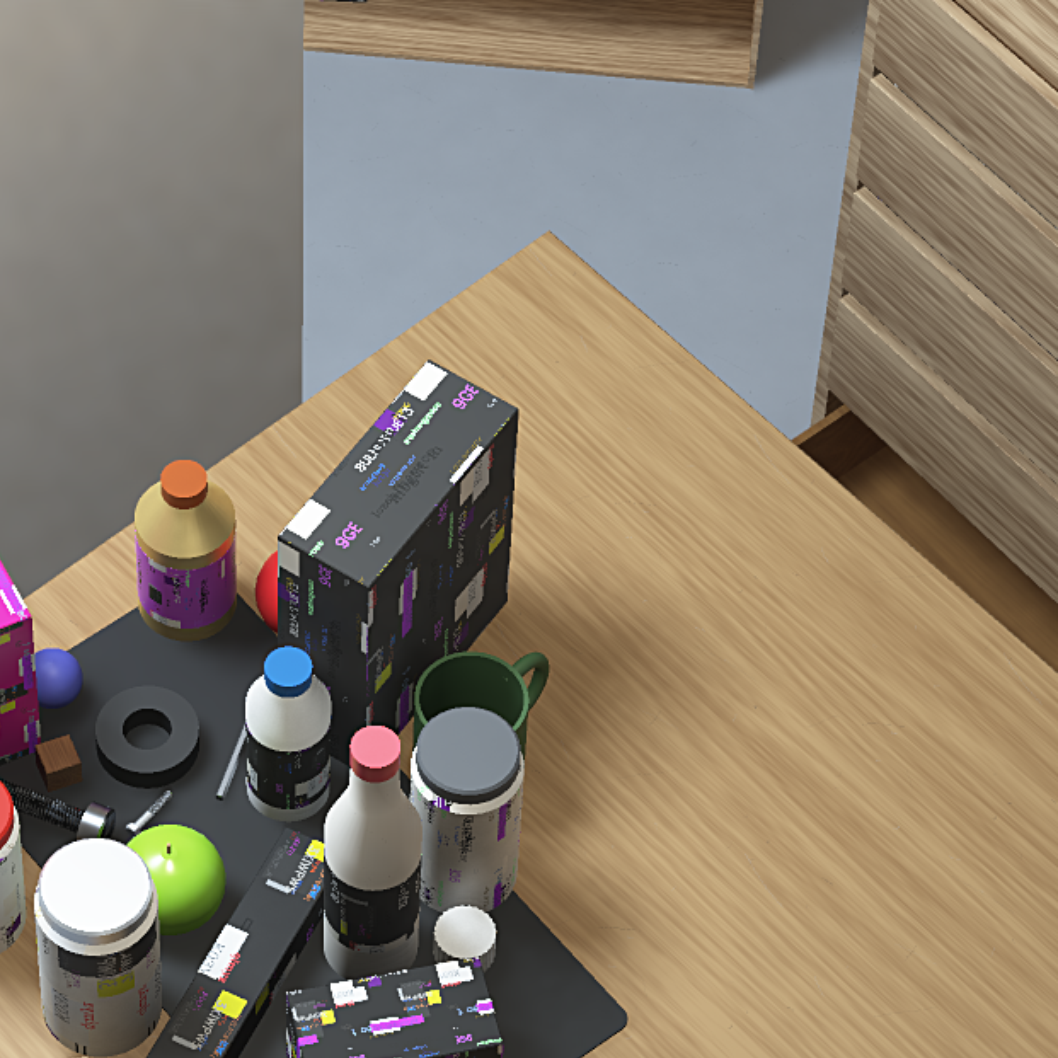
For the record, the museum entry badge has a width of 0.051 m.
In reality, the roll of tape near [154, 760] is 0.07 m wide.
